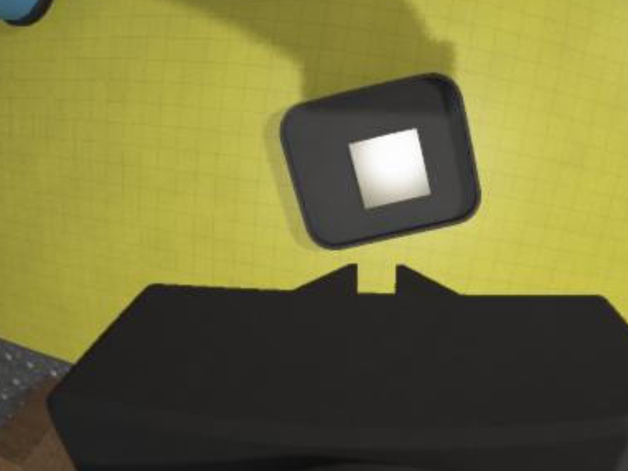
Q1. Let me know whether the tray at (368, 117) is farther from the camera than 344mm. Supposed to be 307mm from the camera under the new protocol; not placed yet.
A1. Yes.

